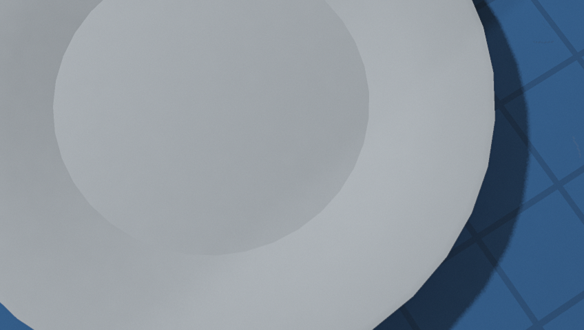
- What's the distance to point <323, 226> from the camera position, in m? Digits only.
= 0.347
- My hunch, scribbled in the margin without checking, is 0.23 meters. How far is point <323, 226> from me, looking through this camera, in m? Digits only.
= 0.347
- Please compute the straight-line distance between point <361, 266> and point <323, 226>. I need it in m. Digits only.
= 0.024
